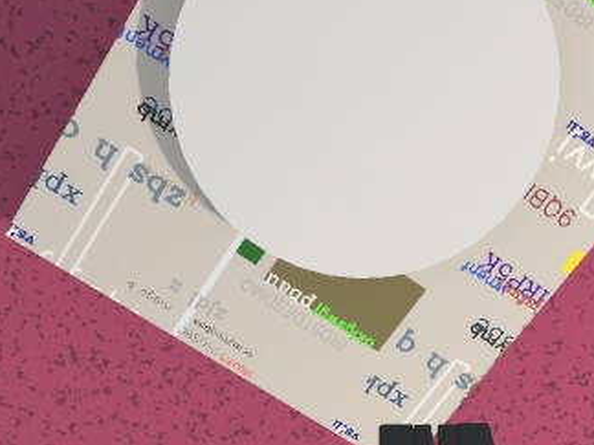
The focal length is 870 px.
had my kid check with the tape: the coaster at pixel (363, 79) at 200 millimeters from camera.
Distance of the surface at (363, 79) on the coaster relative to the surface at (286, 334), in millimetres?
68 millimeters

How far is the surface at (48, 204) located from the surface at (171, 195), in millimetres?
30 millimeters

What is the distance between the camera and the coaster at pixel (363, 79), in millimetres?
200 millimeters

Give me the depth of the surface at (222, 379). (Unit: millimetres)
244 millimeters

